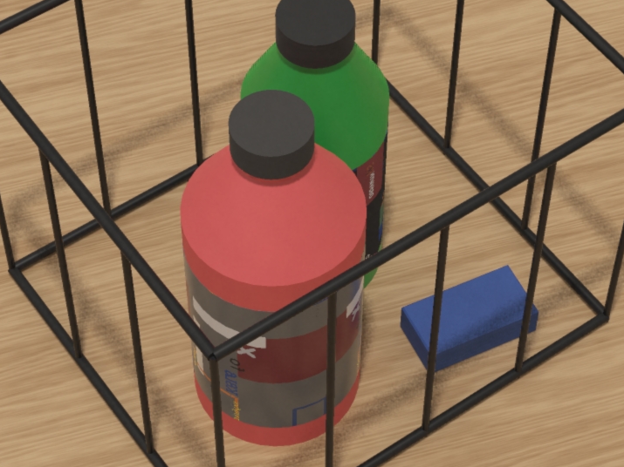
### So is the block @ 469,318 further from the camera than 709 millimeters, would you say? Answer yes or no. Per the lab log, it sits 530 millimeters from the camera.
no

